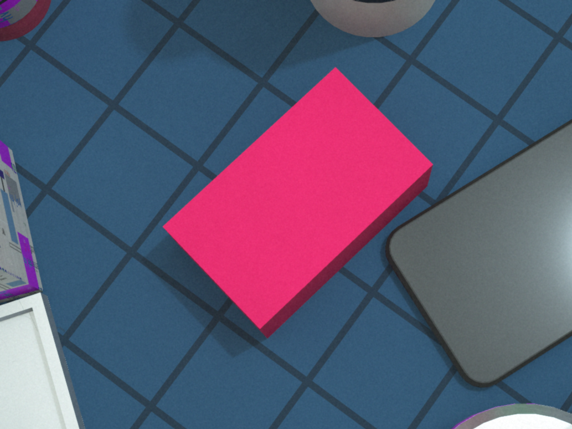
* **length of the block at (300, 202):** 9.2 cm
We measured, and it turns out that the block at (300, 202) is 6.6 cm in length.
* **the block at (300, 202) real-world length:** 6.6 cm
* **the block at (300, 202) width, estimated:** 4.4 cm
